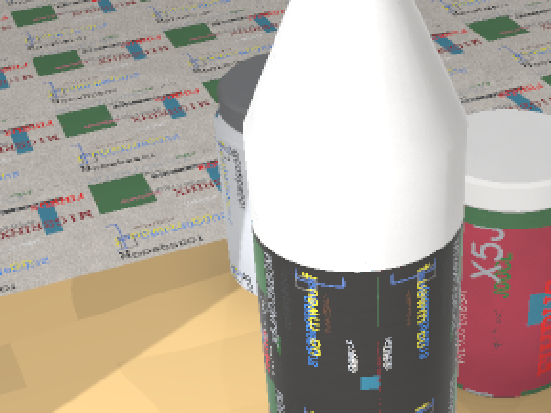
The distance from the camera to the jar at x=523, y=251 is 46 centimeters.
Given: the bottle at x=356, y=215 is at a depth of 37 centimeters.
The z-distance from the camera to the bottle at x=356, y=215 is 37 centimeters.
